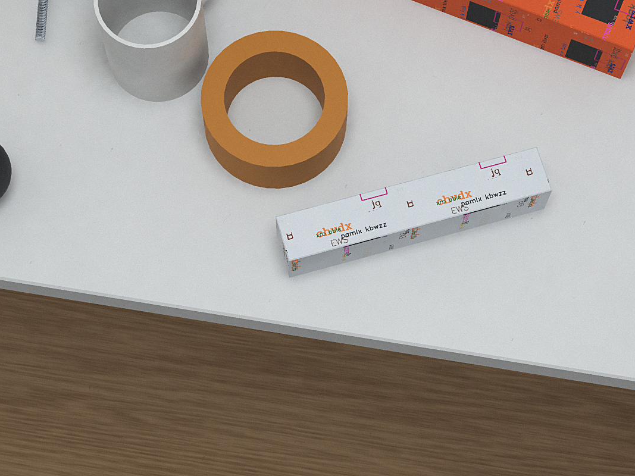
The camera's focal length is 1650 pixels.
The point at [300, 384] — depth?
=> Looks like 6.4 feet.
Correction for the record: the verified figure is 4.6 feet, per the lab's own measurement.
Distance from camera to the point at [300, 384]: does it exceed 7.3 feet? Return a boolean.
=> False
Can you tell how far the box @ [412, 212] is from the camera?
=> That's 2.9 feet.
